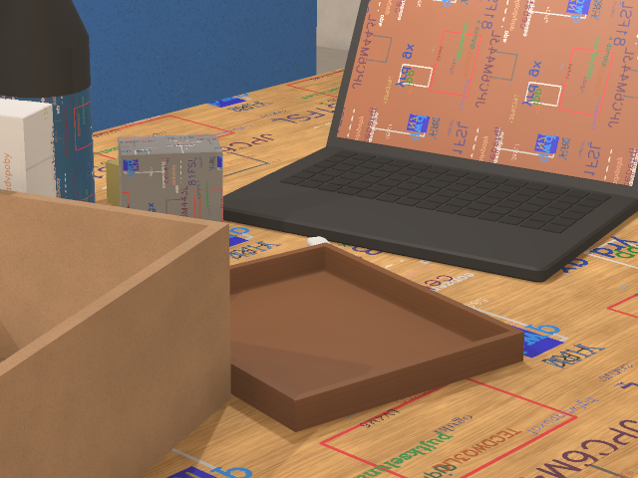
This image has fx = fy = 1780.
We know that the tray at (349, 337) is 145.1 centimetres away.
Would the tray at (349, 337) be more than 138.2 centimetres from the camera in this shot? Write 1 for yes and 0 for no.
1
